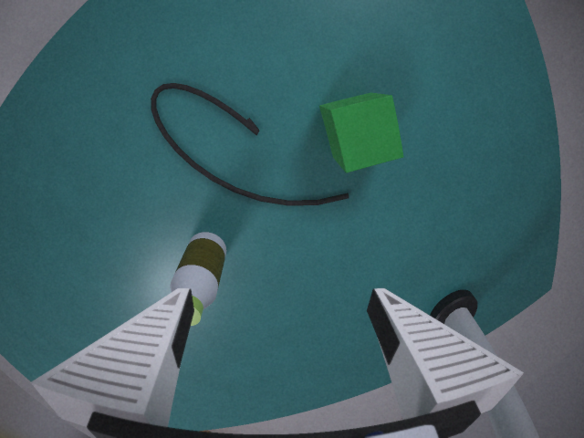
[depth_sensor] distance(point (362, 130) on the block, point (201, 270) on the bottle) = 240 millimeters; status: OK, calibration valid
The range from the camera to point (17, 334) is 513 millimeters.
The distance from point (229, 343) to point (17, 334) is 667 millimeters.
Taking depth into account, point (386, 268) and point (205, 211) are 299 millimeters apart.
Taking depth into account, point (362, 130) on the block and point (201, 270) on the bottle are 240 millimeters apart.
